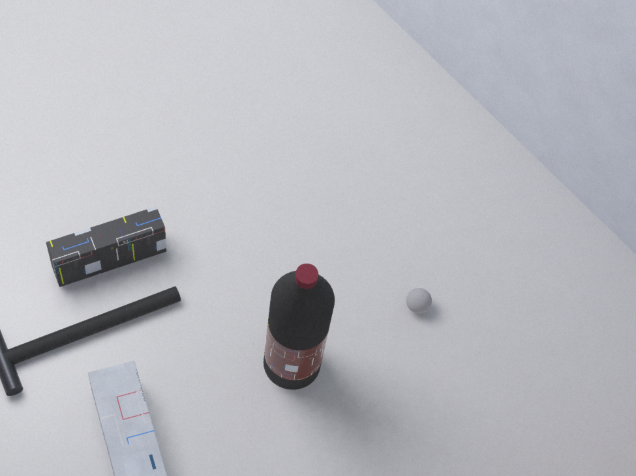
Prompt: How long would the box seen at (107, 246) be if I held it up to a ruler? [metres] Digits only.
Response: 0.18

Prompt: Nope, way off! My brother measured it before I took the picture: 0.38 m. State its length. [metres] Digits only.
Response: 0.38

